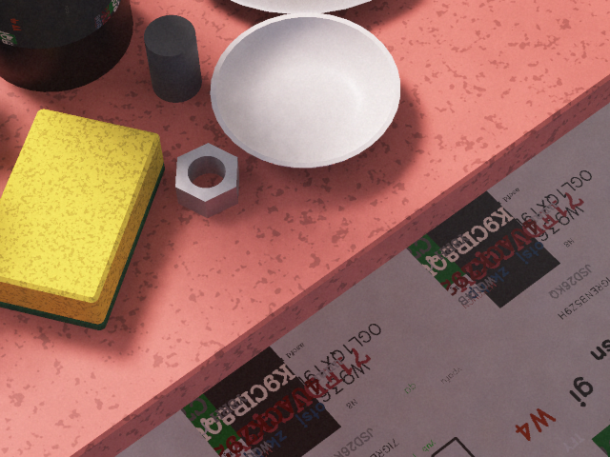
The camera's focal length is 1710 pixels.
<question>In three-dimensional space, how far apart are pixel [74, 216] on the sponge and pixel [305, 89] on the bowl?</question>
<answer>approx 155 mm</answer>
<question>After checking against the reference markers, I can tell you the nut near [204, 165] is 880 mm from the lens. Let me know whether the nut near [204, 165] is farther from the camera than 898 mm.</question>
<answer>no</answer>
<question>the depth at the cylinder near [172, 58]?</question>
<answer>877 mm from the camera.</answer>
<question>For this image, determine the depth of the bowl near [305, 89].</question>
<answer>It's 908 mm away.</answer>
